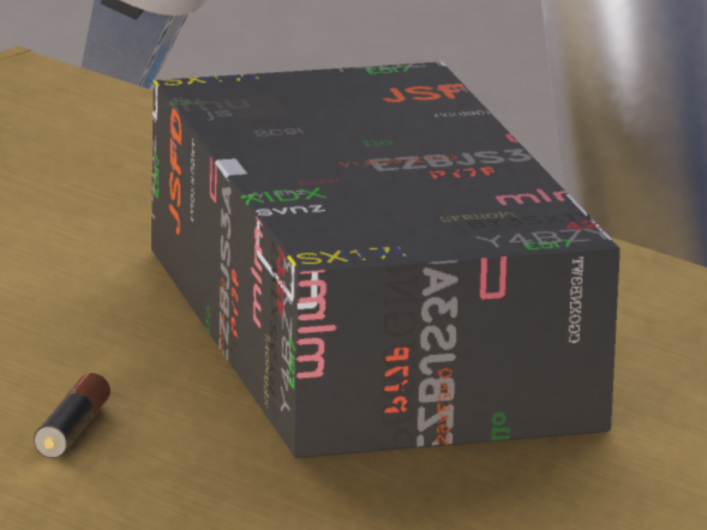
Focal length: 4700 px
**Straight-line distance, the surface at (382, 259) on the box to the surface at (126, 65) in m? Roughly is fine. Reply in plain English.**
They're about 0.5 metres apart.

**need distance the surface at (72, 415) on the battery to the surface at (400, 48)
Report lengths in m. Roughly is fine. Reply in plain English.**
Estimated: 3.4 metres.

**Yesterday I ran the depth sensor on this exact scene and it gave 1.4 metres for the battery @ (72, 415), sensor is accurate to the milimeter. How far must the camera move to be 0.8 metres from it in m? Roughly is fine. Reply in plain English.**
It works out to 0.6 metres.

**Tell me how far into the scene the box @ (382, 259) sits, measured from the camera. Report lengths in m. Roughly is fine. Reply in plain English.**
The depth is 1.4 metres.

